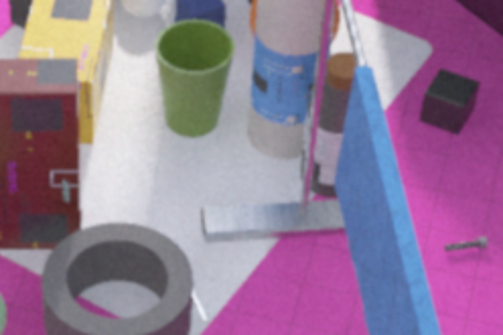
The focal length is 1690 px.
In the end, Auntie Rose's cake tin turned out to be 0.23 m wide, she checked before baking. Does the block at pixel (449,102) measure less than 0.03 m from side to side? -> Nope.
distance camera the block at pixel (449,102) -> 1.38 m.
